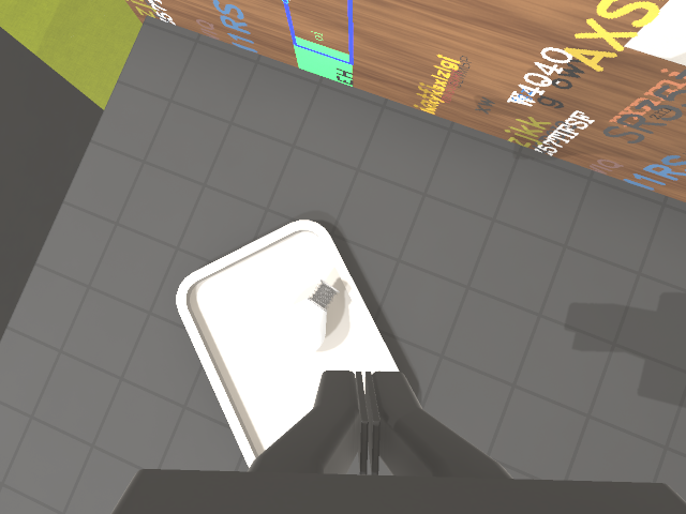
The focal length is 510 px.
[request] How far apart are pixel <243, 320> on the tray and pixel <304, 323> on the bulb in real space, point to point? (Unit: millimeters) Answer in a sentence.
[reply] Measured in 3D, the distance from pixel <243, 320> on the tray to pixel <304, 323> on the bulb is 50mm.
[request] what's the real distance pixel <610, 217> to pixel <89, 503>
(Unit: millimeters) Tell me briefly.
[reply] Measured in 3D, the distance from pixel <610, 217> to pixel <89, 503> is 361mm.
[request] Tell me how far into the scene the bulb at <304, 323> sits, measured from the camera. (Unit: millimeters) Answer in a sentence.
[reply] The distance from the camera to the bulb at <304, 323> is 281mm.
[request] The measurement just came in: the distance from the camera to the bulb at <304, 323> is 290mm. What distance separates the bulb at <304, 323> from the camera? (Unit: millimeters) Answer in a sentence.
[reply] In camera coordinates, the bulb at <304, 323> has a depth of 290mm.
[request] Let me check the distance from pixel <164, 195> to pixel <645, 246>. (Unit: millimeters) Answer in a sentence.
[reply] The vector from pixel <164, 195> to pixel <645, 246> has a length of 306mm.
